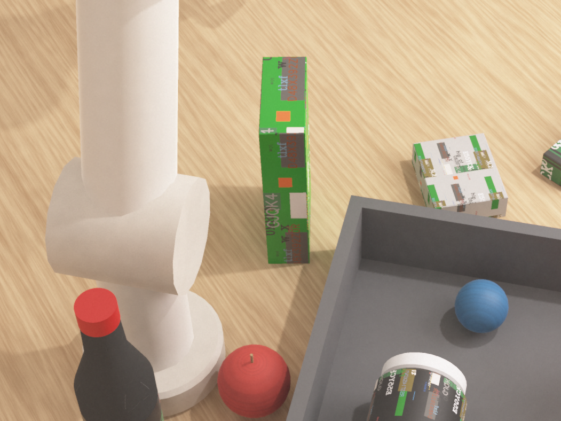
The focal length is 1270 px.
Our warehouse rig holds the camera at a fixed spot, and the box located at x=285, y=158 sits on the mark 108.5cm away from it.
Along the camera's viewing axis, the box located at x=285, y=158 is 108.5cm out.
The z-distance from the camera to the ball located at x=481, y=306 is 109.6cm.
